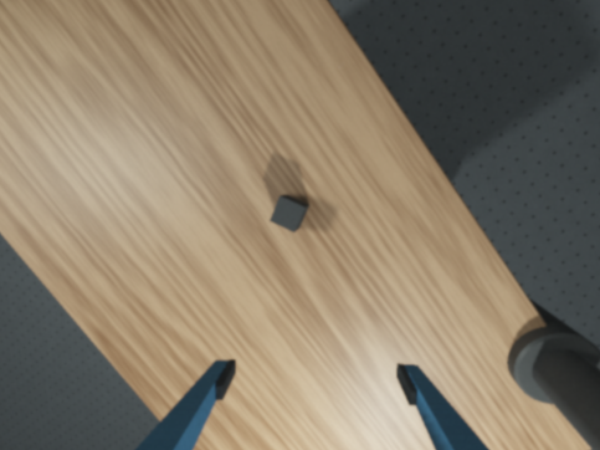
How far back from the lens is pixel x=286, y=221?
33.3 cm
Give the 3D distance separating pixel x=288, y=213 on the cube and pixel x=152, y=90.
22.3 cm
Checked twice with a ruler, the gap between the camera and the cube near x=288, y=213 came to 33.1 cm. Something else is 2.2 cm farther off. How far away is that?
35.3 cm
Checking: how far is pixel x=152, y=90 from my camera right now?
37.5 cm
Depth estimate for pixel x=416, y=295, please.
34.6 cm
